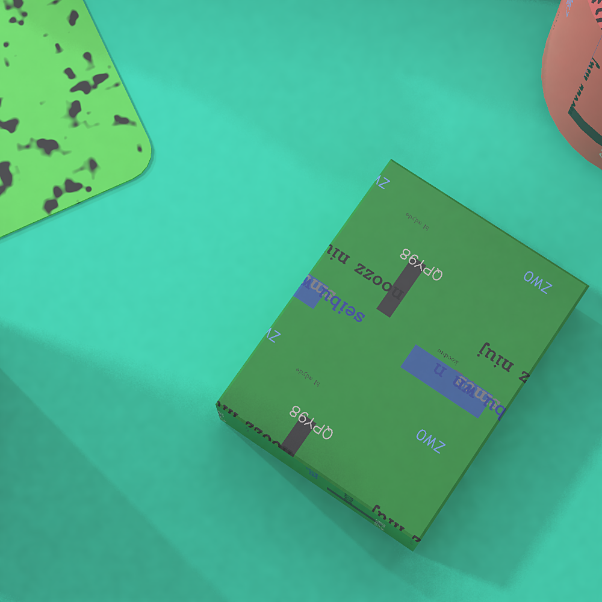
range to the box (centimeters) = 43.6
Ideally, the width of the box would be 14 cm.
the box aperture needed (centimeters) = 7.1
